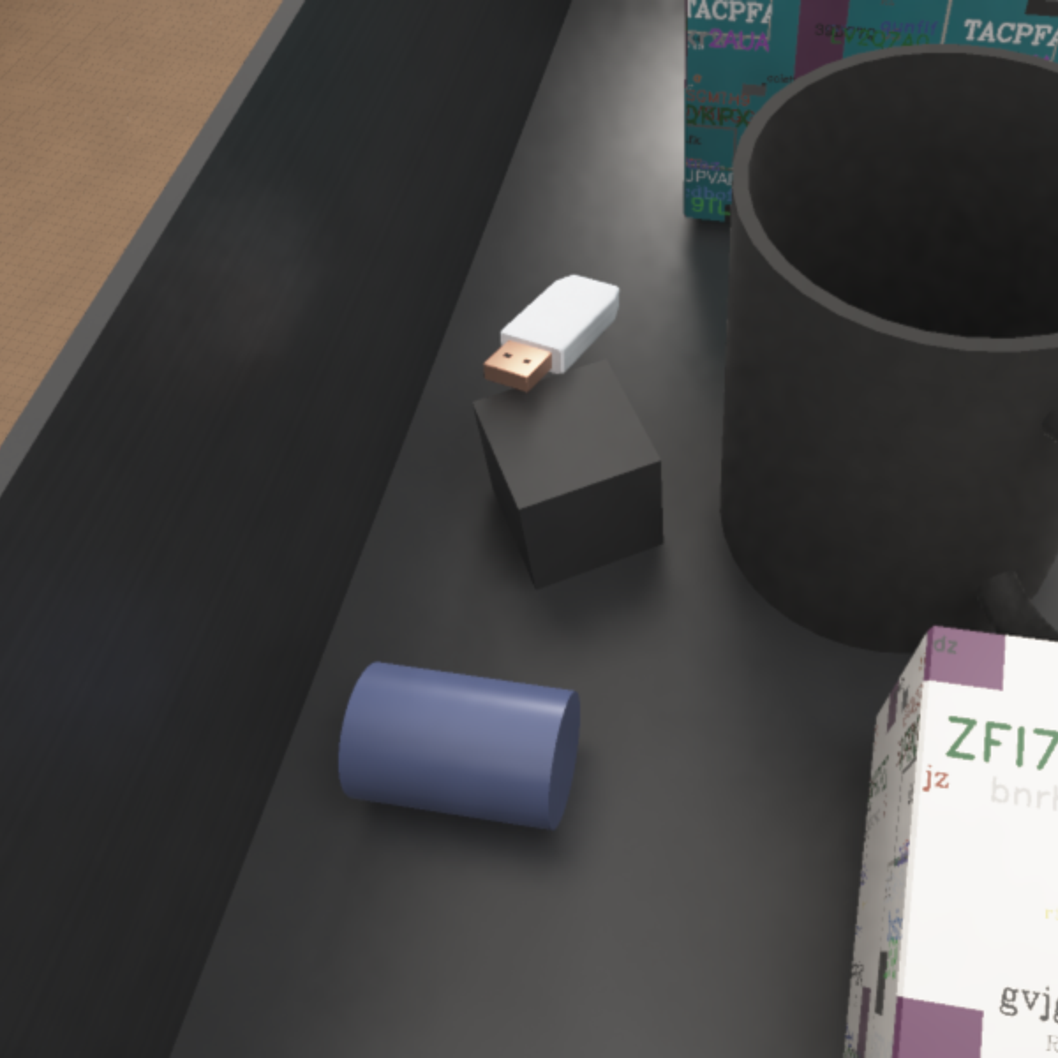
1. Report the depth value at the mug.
The camera depth at the mug is 8.1 in.
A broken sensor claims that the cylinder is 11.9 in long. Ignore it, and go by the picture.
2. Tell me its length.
The span of the cylinder along its longest direction is 1.9 in.
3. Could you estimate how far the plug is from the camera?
The distance between the lens and the plug is 11 in.
